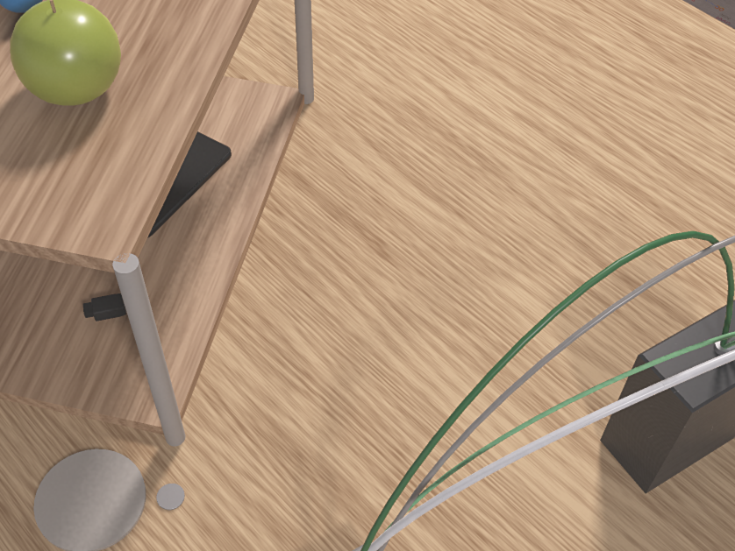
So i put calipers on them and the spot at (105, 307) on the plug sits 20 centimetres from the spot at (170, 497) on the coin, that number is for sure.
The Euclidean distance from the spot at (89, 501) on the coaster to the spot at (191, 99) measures 35 centimetres.
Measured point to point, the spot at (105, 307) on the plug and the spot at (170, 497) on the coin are 20 centimetres apart.
